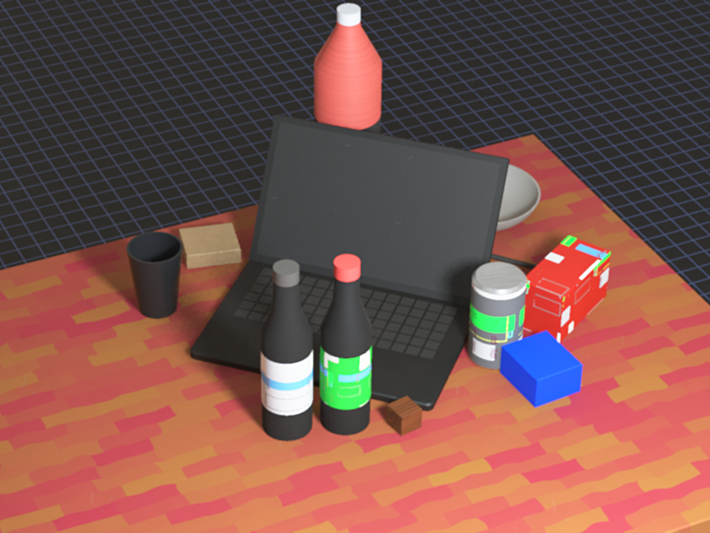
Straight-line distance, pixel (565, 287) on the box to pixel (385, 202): 0.9 ft.
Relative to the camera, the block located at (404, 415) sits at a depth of 8.4 ft.
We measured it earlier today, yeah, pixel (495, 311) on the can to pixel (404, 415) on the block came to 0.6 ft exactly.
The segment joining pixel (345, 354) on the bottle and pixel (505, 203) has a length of 1.9 ft.
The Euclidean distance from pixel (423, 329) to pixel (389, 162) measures 0.8 ft.
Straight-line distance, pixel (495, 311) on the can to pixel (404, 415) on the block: 0.6 ft.
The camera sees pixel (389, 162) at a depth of 9.4 ft.
